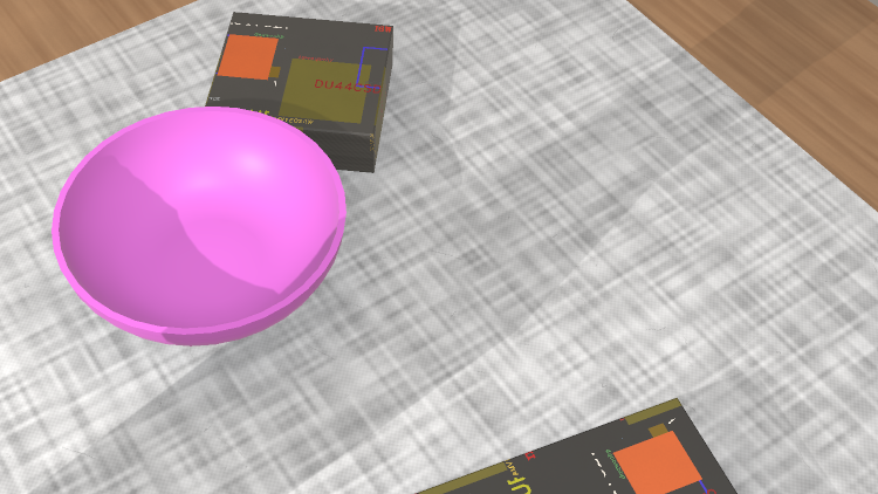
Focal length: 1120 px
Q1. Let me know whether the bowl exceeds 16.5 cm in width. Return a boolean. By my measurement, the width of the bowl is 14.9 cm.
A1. false

